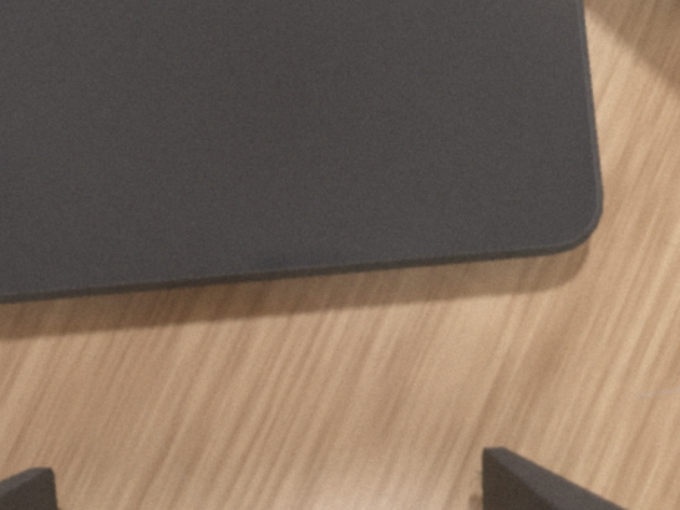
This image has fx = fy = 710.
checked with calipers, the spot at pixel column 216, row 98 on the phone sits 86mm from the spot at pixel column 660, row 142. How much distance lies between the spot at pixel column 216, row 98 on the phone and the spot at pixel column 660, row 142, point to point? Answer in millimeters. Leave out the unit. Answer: 86
